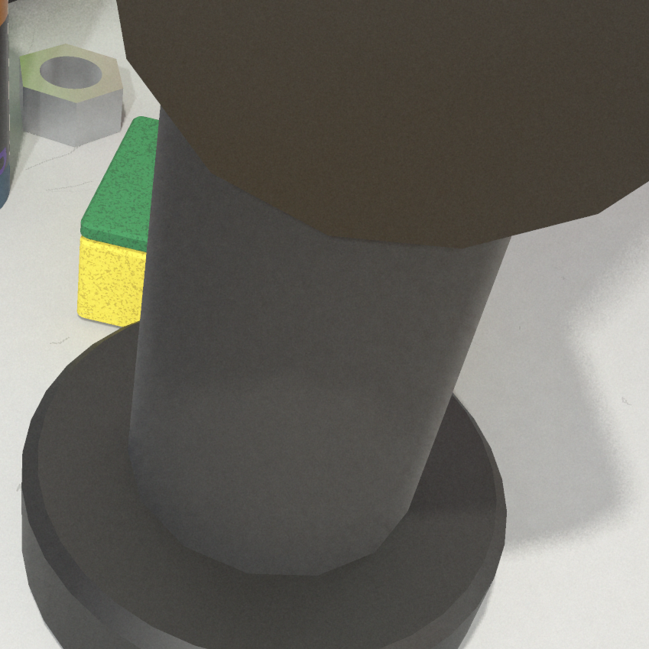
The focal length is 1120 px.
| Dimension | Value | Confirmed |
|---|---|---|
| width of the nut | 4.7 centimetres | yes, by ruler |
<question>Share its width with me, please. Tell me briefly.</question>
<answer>4.7 centimetres wide.</answer>
